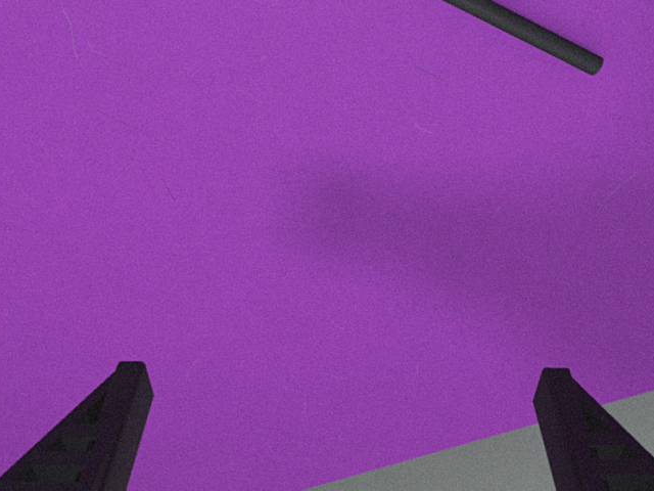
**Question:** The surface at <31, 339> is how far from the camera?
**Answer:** 338 mm

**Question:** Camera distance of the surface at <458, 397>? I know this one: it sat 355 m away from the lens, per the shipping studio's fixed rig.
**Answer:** Roughly 355 mm. The 355 m figure must have the wrong number or unit.

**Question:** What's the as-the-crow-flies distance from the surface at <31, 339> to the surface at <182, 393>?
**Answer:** 85 mm

